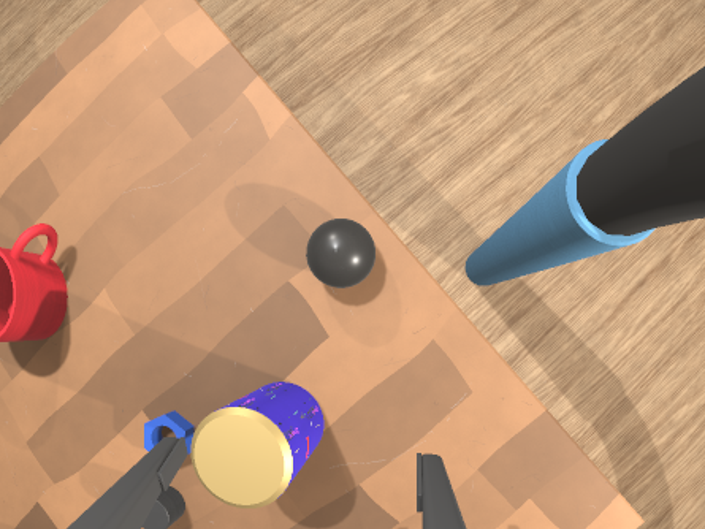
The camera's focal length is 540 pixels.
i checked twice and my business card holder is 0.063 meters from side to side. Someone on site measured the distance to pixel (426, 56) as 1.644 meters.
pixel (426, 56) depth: 1.644 meters.
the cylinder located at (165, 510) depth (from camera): 0.495 meters.
